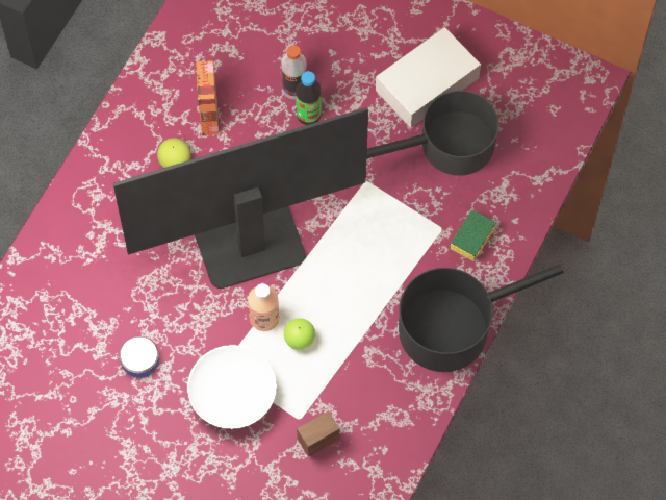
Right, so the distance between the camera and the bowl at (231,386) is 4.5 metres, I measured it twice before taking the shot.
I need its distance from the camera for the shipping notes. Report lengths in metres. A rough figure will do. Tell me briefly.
The stated value is 4.5 metres.
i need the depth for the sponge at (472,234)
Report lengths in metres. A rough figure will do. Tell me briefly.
4.6 metres from the camera.
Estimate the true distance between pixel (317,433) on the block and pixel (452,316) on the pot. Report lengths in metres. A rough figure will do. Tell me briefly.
Straight line: 0.4 metres.
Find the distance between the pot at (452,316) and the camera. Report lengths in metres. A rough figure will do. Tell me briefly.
4.6 metres.
